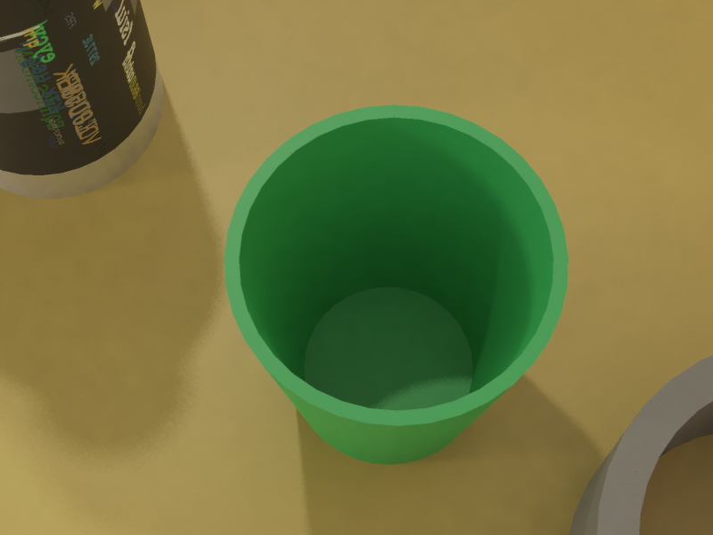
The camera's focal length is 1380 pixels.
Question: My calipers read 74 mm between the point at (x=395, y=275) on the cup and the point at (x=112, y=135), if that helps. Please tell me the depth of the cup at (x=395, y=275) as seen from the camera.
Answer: 321 mm

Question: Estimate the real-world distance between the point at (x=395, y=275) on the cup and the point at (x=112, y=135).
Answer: 74 mm

